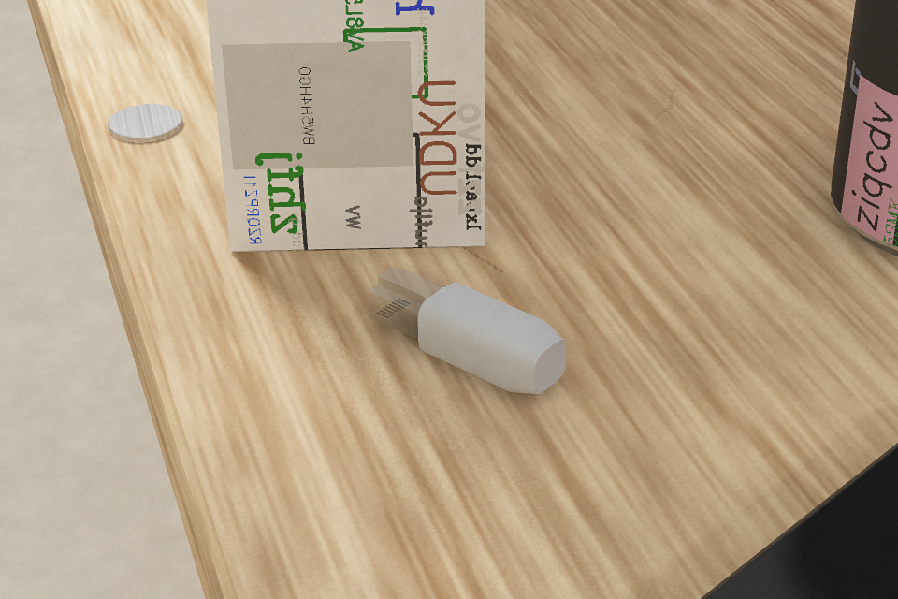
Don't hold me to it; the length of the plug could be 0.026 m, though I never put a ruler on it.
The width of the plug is 0.016 m.
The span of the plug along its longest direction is 0.046 m.
